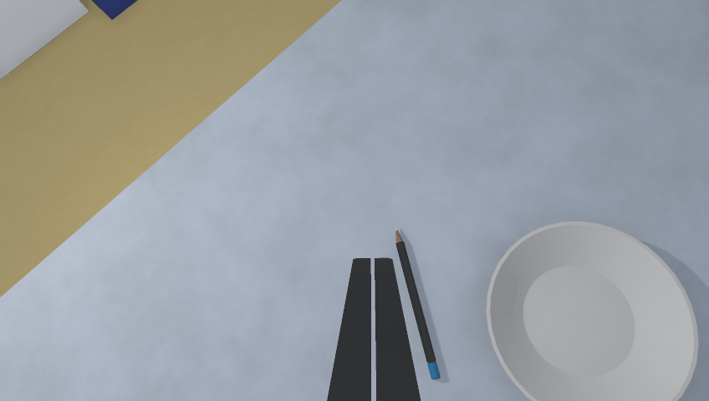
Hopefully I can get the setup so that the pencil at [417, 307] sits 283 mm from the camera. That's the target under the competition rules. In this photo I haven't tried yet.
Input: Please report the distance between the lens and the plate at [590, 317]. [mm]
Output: 342
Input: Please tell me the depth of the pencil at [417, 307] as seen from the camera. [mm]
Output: 352
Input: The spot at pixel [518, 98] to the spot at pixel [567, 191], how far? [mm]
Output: 103
